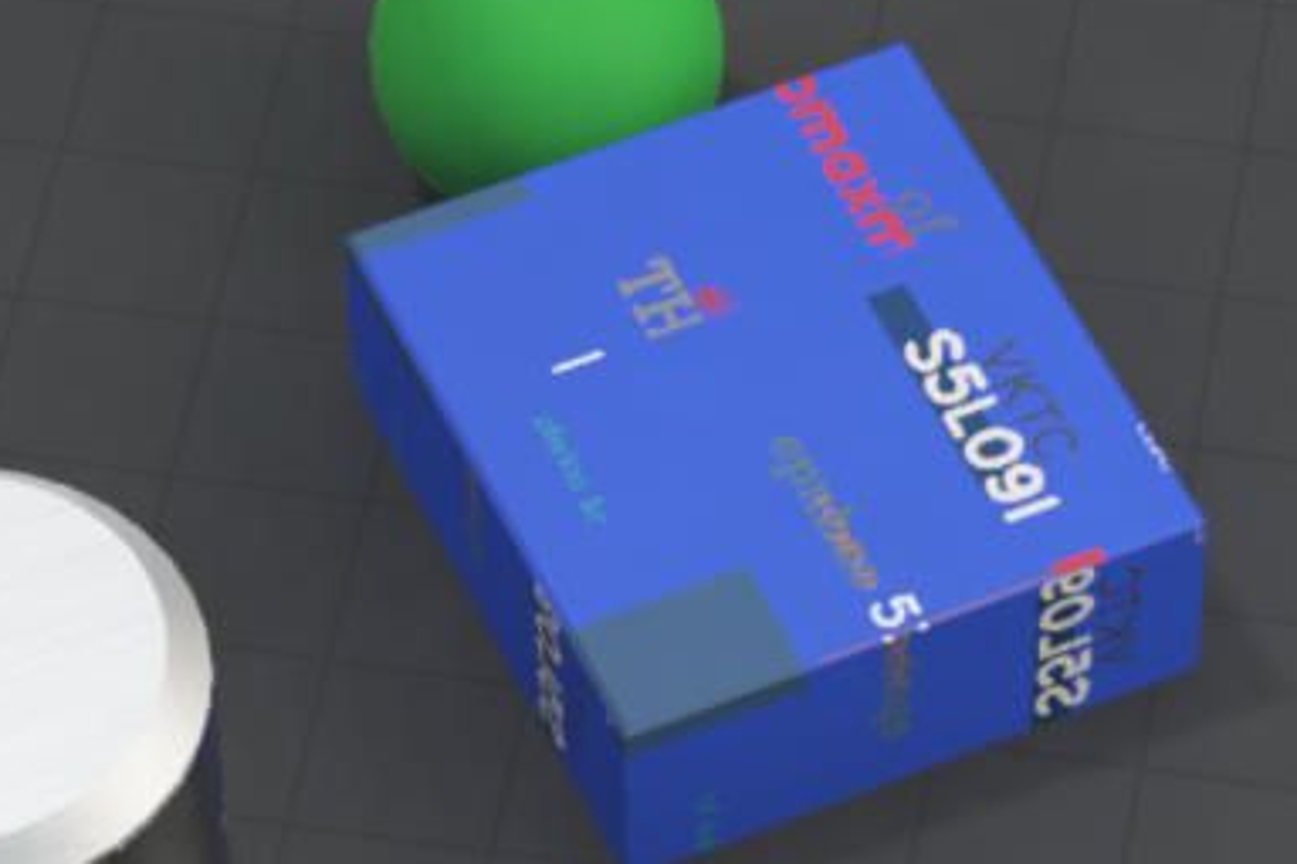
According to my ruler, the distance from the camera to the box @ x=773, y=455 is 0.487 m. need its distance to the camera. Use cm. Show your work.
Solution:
Depth: about 48.7 cm (from the question)
So the depth is 48.7 cm.
